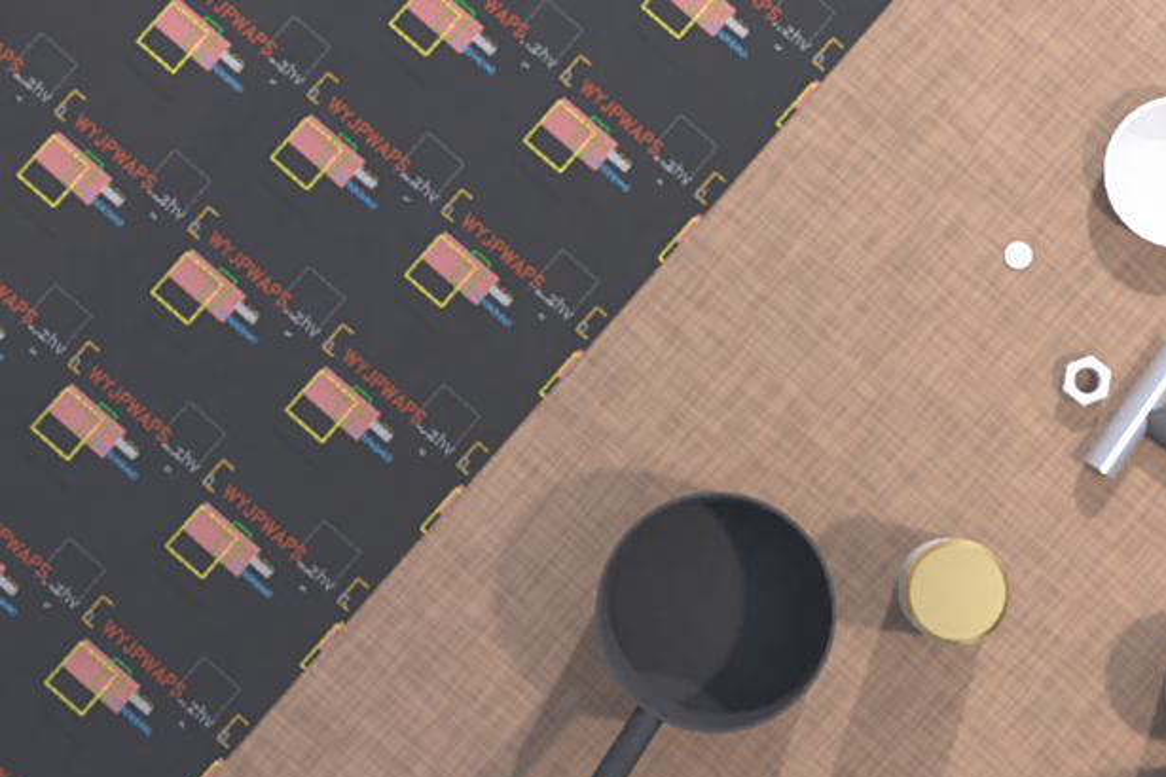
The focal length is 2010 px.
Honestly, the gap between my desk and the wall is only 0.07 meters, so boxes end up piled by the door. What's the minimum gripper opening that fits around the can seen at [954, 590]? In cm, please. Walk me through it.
Depth ≈ 139.5 cm
Edge pixels: (914, 550), (992, 628)
Size in pixels = √((992 - 914)² + (628 - 550)²) = 110 px
Actual size = depth × size in pixels / focal length = 139.5 × 110 / 2010 = 7.6 cm
